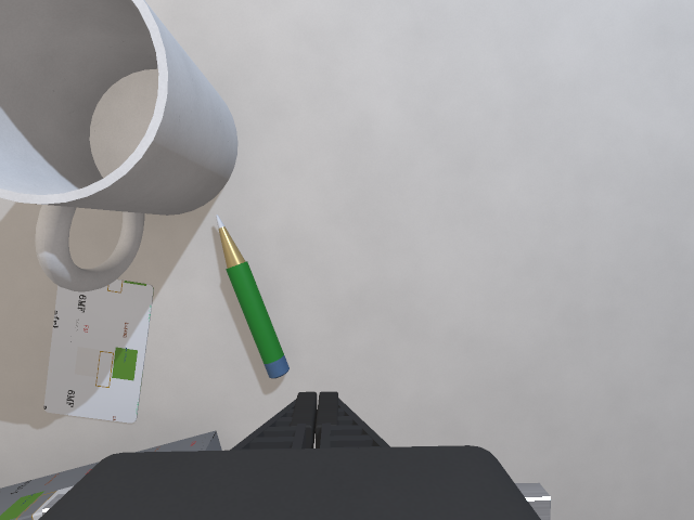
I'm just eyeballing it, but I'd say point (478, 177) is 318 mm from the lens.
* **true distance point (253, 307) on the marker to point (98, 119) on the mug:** 136 mm
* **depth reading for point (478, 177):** 231 mm
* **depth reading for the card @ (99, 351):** 226 mm
